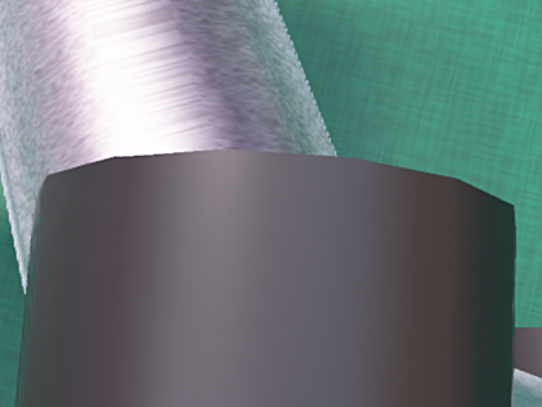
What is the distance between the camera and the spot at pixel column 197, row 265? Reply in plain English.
The spot at pixel column 197, row 265 sits 18.1 centimeters from the camera.

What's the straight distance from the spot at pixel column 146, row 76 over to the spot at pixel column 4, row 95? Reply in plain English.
The direct distance between the spot at pixel column 146, row 76 and the spot at pixel column 4, row 95 works out to 3.1 centimeters.

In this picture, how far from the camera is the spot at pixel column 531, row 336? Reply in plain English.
Seen from the camera, the spot at pixel column 531, row 336 lies at a depth of 30.7 centimeters.

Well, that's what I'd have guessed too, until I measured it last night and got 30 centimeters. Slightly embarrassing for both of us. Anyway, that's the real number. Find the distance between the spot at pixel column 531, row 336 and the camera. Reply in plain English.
The spot at pixel column 531, row 336 is at a depth of 30 centimeters.

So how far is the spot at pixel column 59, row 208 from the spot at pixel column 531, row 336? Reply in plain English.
The distance from the spot at pixel column 59, row 208 to the spot at pixel column 531, row 336 is 13.7 centimeters.

